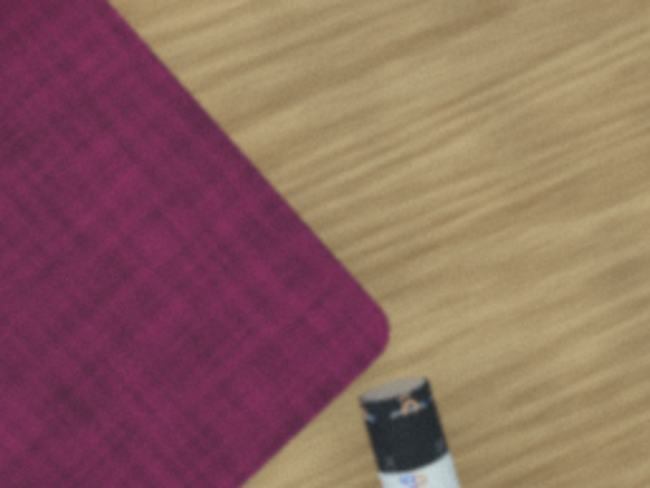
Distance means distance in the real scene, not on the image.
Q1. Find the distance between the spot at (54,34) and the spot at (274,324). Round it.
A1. approx 9 cm

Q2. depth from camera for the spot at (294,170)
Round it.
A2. The spot at (294,170) sits about 27 cm away.

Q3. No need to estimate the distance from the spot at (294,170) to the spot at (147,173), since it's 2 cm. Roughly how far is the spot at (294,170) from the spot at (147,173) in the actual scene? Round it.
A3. Straight line: 2 cm.

